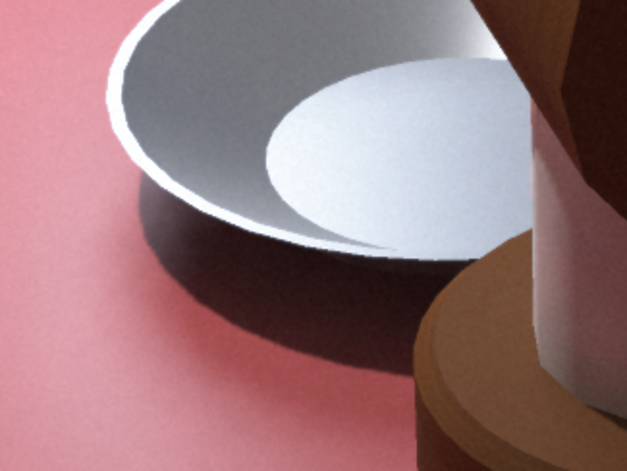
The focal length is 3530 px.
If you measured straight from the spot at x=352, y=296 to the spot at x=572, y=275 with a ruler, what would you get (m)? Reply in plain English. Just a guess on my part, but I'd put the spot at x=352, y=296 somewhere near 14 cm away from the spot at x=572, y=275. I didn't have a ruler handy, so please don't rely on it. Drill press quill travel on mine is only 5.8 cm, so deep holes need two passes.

approx 0.117 m

